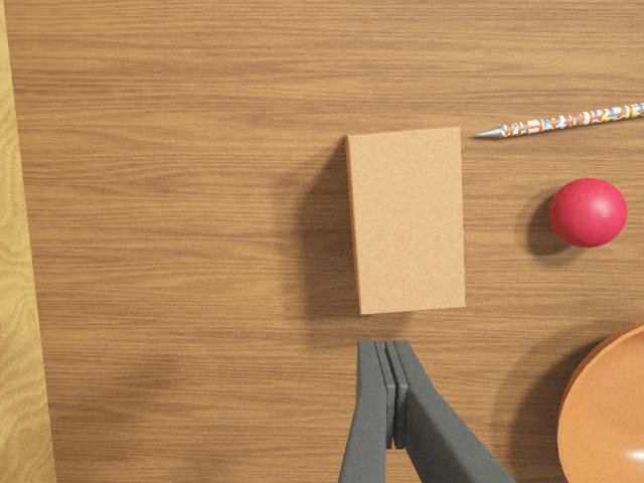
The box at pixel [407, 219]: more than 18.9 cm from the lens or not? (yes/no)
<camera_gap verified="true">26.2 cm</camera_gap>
yes
